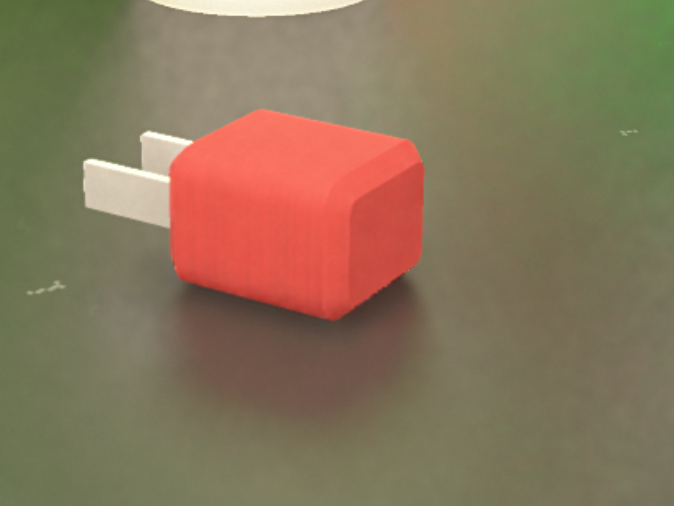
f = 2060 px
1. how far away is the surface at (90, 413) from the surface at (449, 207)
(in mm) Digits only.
77
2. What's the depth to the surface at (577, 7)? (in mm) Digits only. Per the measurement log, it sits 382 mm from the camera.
382
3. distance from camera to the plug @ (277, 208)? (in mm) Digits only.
248
